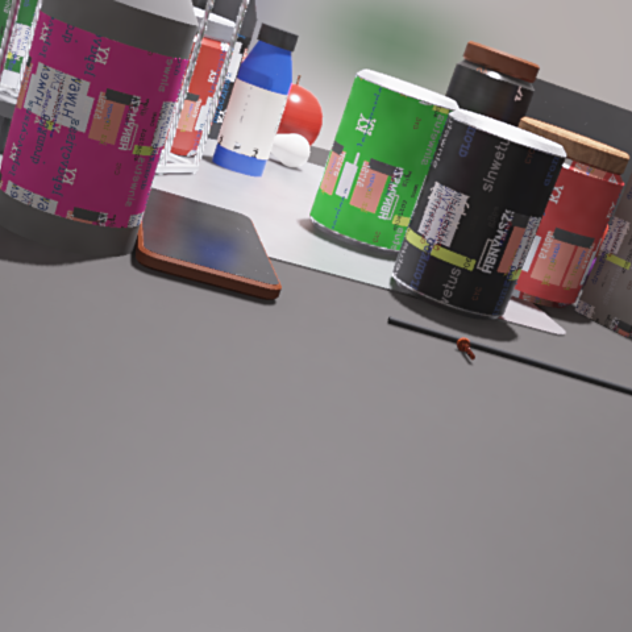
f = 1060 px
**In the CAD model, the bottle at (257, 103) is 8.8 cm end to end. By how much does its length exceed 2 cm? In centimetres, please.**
It works out to 6.8 cm.

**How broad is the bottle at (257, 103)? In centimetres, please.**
For the bottle at (257, 103), the width is 3.2 cm.

